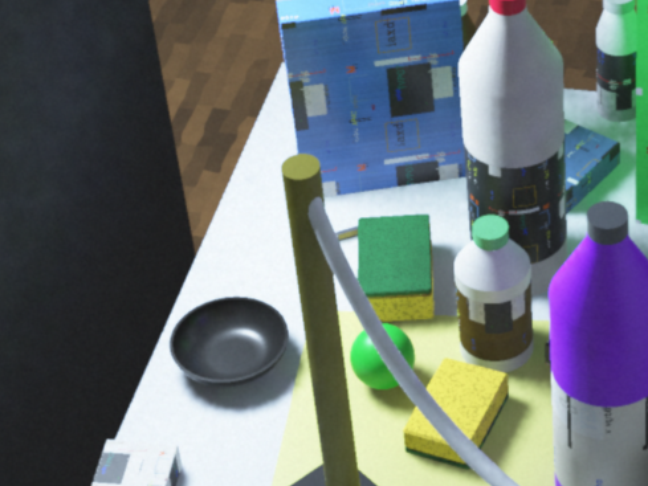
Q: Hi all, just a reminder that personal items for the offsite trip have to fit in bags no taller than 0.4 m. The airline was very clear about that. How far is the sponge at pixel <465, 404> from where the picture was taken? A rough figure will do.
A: 1.8 m
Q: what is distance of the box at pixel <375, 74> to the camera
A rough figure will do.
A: 1.9 m
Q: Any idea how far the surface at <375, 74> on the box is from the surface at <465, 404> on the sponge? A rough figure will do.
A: 0.3 m
